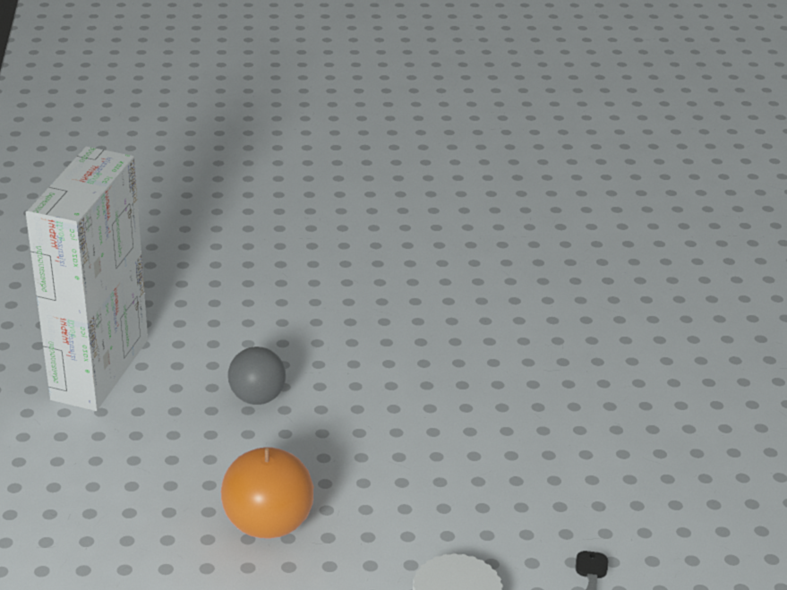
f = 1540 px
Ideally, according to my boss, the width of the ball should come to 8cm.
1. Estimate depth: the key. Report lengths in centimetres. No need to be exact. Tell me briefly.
It's about 102cm away.
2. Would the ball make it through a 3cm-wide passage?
No.
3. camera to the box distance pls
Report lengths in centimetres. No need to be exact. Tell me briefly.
Approximately 107cm.
